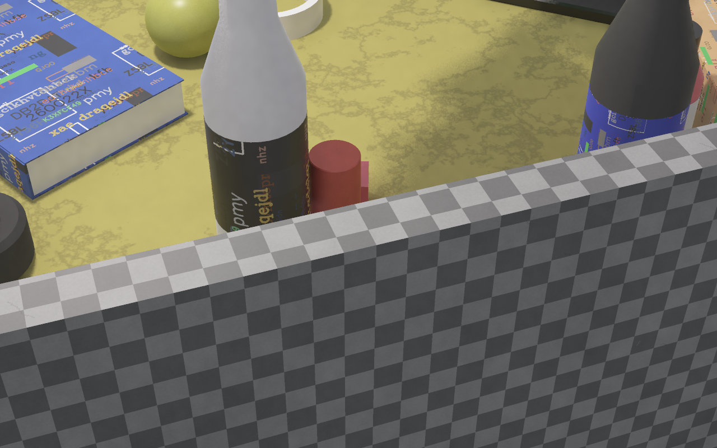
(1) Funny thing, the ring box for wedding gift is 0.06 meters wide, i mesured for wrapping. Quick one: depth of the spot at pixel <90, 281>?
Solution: 0.314 meters
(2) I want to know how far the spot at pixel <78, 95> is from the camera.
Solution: 0.79 meters
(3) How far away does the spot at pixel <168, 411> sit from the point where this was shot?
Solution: 0.343 meters
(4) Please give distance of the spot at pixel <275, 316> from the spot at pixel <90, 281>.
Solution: 0.056 meters
